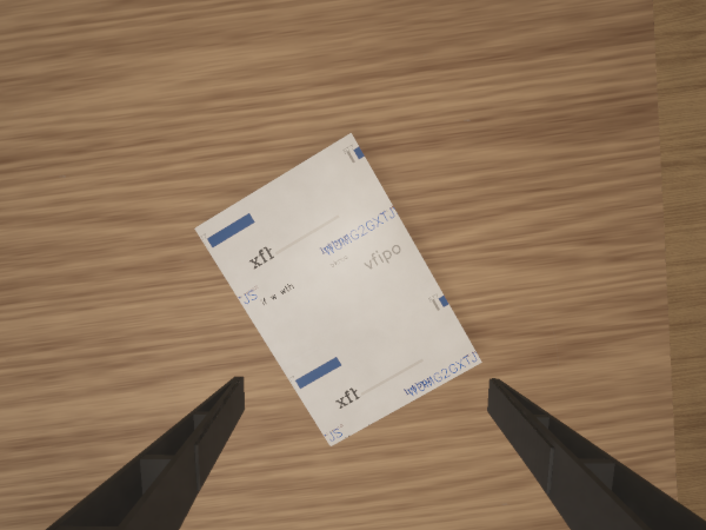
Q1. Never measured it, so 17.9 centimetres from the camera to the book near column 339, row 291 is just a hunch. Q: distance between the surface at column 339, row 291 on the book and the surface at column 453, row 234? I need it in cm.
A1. 9.7 centimetres or so.

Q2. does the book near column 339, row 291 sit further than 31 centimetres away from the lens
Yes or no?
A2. no

